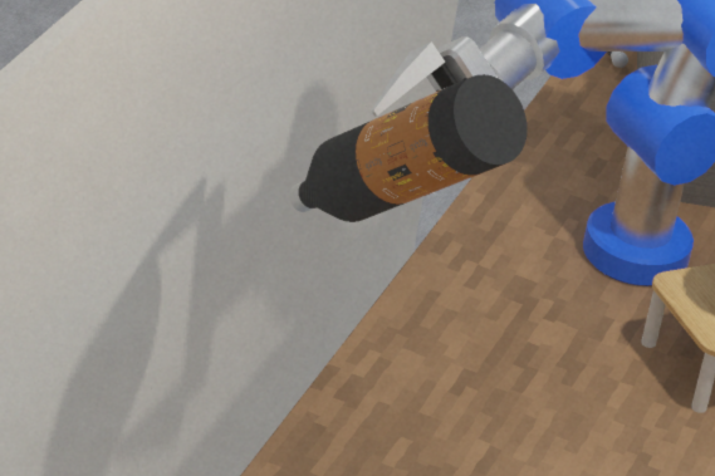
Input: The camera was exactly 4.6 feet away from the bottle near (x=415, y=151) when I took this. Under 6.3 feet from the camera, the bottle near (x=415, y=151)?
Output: yes
